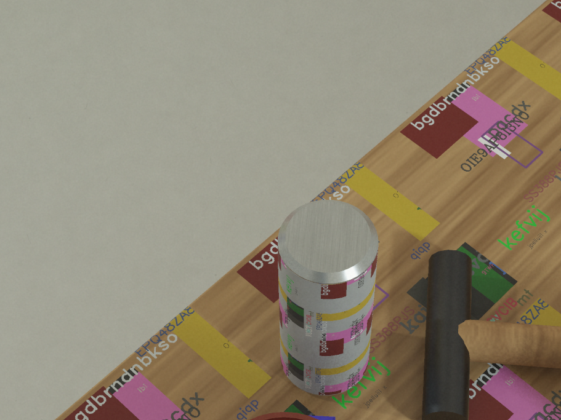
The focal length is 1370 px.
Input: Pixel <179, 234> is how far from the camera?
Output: approximately 191.5 centimetres
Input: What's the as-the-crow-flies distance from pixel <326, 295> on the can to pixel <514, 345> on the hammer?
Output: approximately 14.9 centimetres
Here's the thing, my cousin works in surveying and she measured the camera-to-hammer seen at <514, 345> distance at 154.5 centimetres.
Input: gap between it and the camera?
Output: 154.5 centimetres
